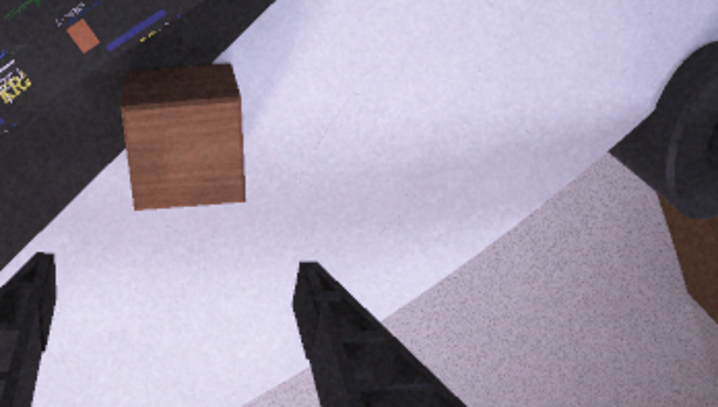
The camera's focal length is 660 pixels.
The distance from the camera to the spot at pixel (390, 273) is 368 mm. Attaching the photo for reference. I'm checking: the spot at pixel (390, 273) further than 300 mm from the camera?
yep
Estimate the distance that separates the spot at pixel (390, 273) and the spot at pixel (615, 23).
182 mm
